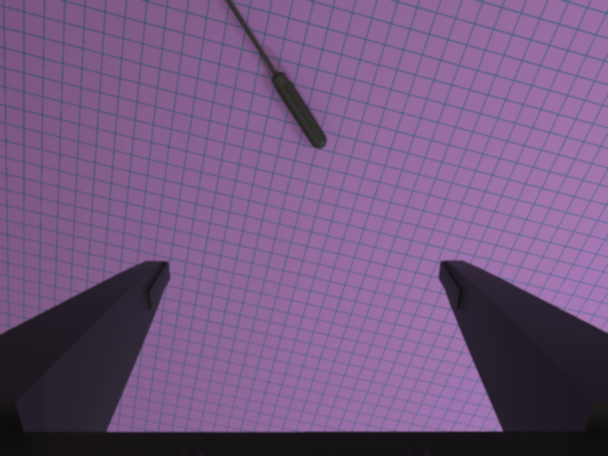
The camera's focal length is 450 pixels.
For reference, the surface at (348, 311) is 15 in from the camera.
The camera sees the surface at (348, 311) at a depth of 15 in.
